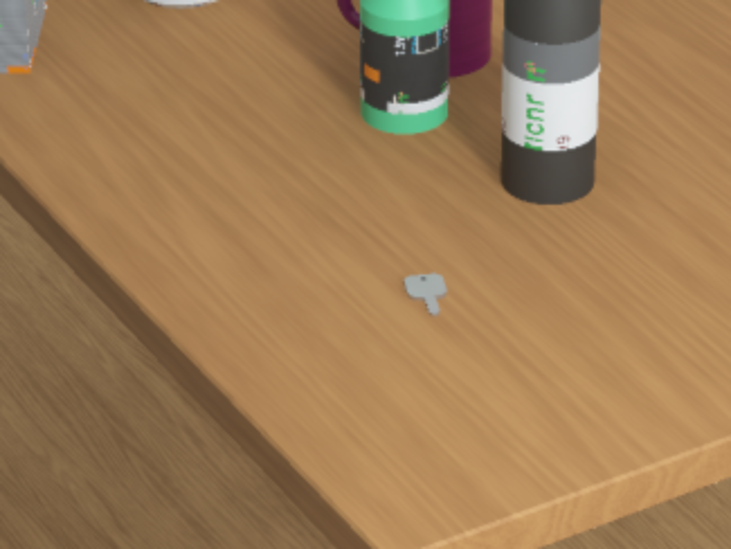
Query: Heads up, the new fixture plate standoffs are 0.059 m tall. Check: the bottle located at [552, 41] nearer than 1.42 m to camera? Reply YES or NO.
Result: NO.
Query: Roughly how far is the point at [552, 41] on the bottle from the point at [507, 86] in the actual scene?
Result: 0.05 m.
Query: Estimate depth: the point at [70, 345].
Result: 3.5 m.
